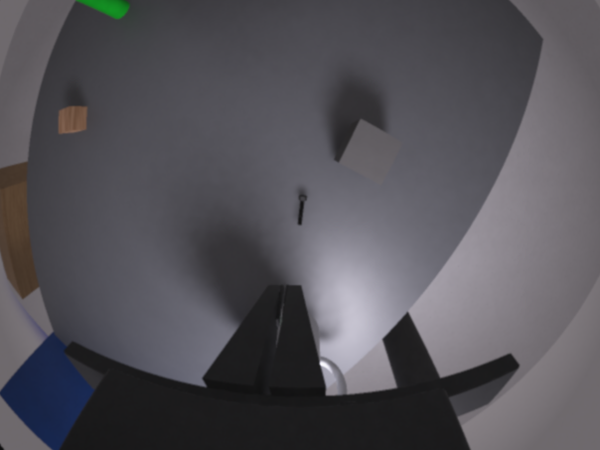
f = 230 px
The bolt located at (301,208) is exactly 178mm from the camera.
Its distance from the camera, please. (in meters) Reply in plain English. Measured from the camera, the bolt located at (301,208) is 0.178m away.
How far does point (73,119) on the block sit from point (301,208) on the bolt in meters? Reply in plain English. The 3D distance between point (301,208) on the bolt and point (73,119) on the block comes to 0.25m.
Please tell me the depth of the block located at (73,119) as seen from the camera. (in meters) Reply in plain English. Seen from the camera, the block located at (73,119) lies at a depth of 0.138m.
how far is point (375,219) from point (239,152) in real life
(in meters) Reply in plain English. The distance from point (239,152) to point (375,219) is 0.119m.
